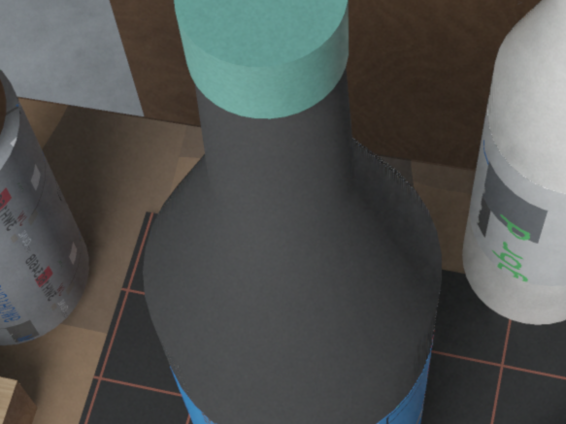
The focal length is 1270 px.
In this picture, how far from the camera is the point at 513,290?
19.2 inches
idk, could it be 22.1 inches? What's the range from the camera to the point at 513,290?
19.2 inches
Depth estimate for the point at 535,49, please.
14.8 inches
